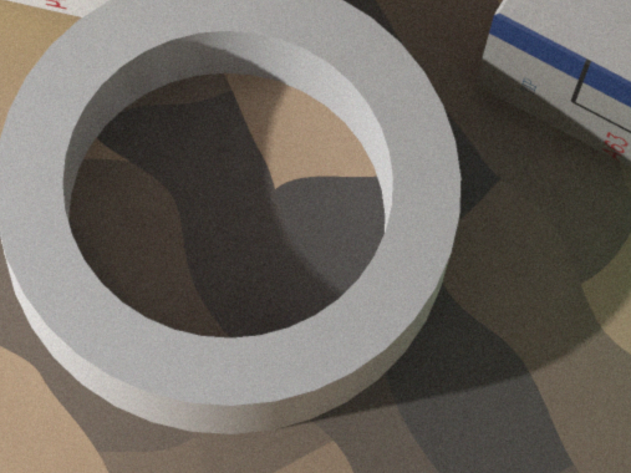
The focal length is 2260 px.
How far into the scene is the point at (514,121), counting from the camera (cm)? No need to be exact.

56cm

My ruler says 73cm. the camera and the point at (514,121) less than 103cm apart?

Yes

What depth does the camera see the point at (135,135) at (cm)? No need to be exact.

72cm

